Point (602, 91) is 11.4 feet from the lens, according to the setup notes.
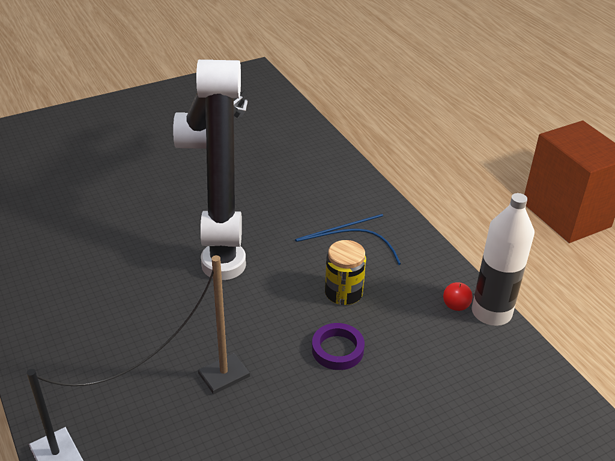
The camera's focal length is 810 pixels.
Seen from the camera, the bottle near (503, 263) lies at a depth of 4.7 feet.
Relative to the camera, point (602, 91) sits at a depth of 11.4 feet.
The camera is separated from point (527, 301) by 8.2 feet.
